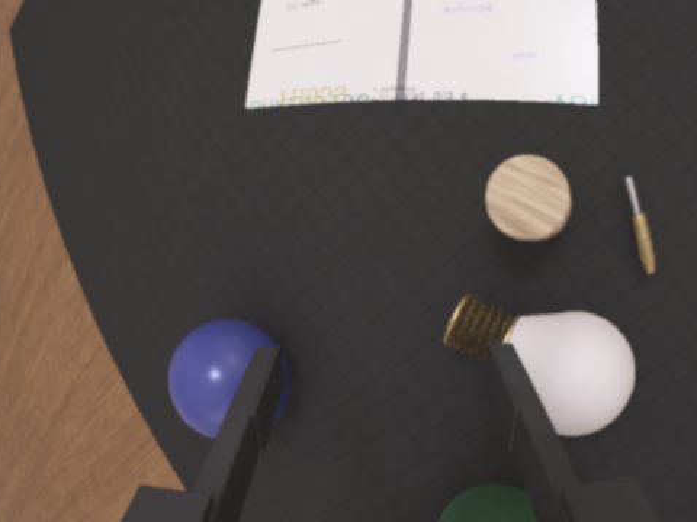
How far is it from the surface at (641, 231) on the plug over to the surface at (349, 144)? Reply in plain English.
From the surface at (641, 231) on the plug to the surface at (349, 144) it is 0.159 meters.
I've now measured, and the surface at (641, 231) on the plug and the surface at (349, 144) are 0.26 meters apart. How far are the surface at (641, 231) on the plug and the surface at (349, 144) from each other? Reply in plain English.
Taking depth into account, the surface at (641, 231) on the plug and the surface at (349, 144) are 0.26 meters apart.
